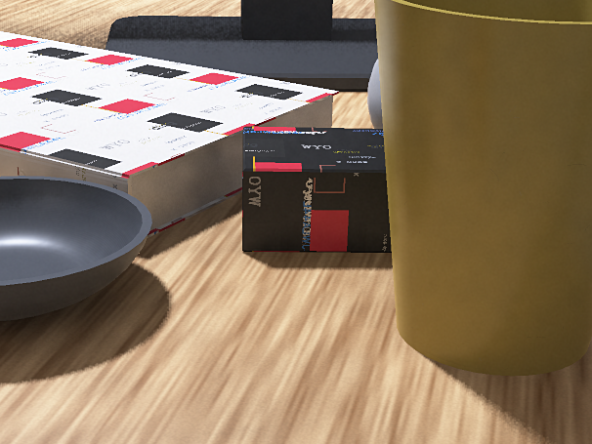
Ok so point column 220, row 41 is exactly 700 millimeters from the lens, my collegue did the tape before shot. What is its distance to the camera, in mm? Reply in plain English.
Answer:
It's 700 millimeters away.
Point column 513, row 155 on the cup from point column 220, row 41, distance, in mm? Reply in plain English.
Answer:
442 millimeters
